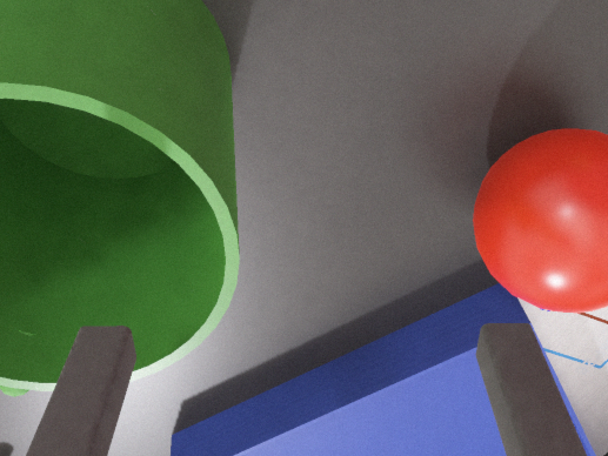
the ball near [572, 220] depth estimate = 20.3 centimetres
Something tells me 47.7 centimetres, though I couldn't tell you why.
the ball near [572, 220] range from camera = 20.3 centimetres
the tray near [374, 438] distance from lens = 35.3 centimetres
